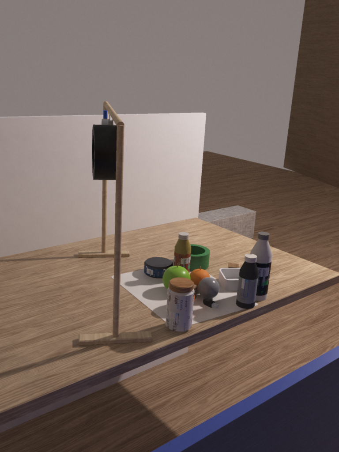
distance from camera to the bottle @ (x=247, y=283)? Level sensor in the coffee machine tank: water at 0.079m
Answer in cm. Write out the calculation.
Physical span: about 14.2 cm
Edges: (245, 308), (251, 253)
Apparent span = sqrt((251 - 245)^2 + (308 - 253)^2) = 55 px
Focal length: about 490 px
Distance from the camera = focal length * physical span / apparent span = 490 * 14.2 / 55 = 126.5 cm
